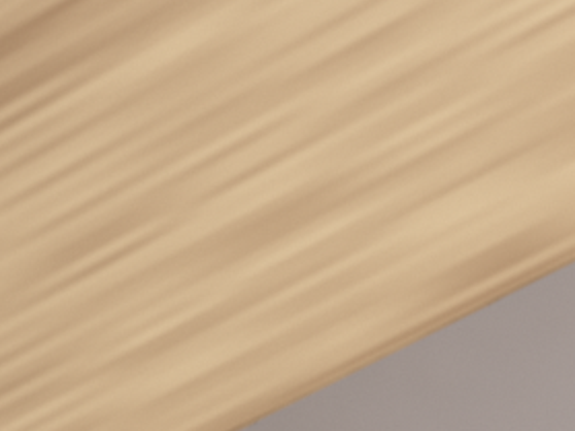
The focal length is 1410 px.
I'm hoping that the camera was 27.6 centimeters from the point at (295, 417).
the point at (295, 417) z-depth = 57.4 centimeters.
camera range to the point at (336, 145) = 25 centimeters.
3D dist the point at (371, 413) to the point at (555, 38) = 32 centimeters.
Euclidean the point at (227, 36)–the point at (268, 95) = 1.3 centimeters.
